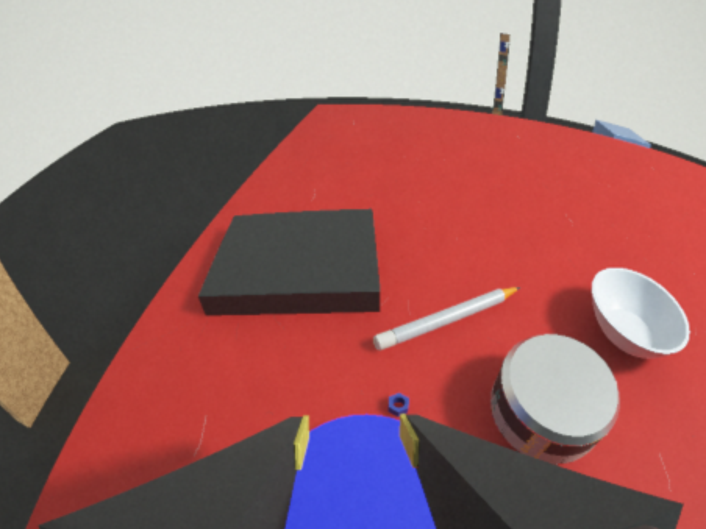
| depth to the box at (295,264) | 313 millimeters |
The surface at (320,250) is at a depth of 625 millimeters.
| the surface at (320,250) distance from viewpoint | 625 millimeters |
